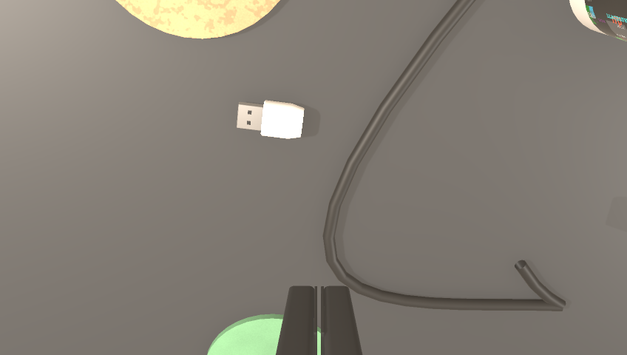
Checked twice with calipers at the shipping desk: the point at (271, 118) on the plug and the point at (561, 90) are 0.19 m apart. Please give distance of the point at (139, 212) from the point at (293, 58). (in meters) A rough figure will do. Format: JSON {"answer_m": 0.16}
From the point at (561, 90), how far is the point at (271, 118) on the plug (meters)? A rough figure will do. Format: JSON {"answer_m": 0.19}
